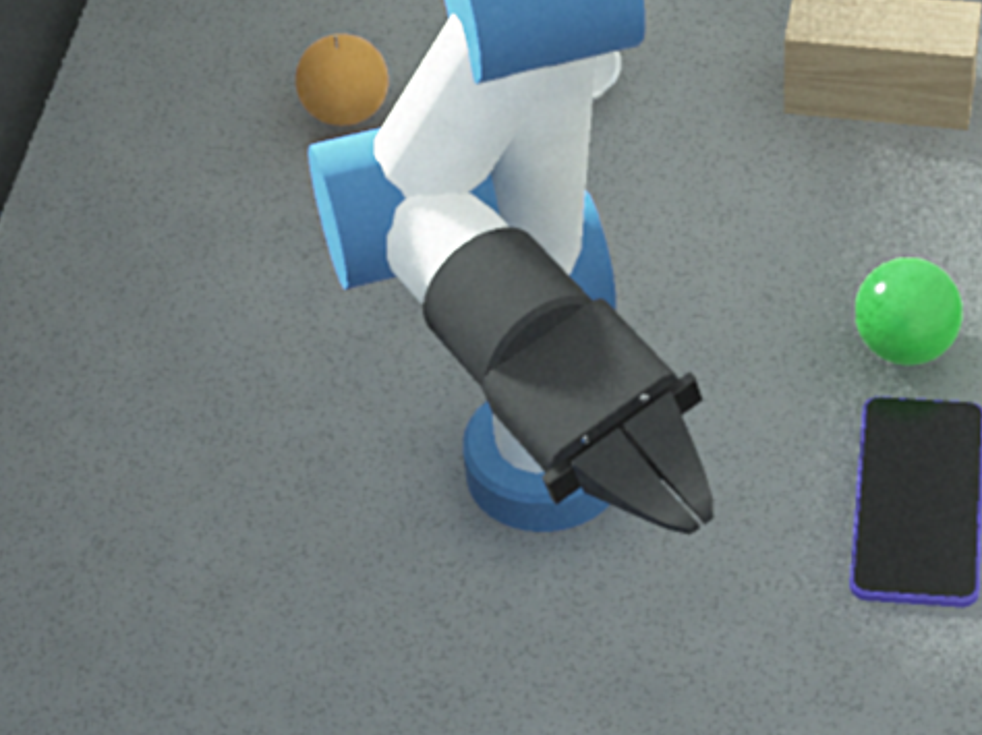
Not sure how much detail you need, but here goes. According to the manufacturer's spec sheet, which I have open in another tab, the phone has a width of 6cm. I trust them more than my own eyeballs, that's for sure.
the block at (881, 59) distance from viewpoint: 152cm
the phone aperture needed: 6cm
